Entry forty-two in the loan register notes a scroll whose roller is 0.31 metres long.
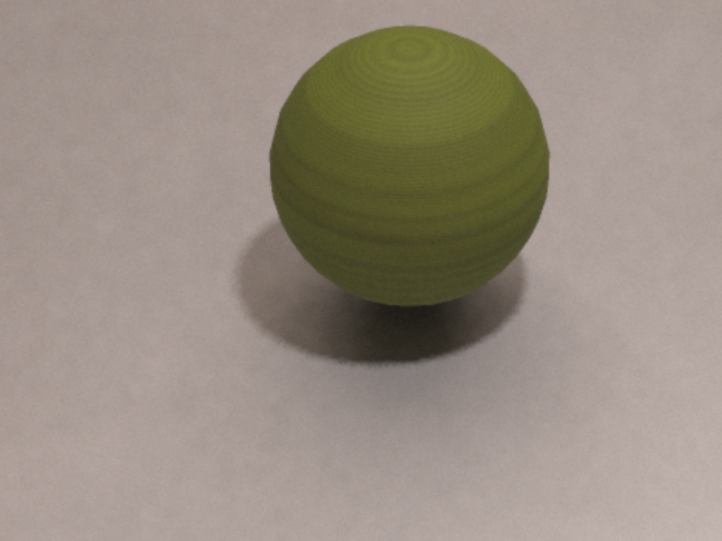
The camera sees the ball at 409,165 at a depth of 0.56 metres.
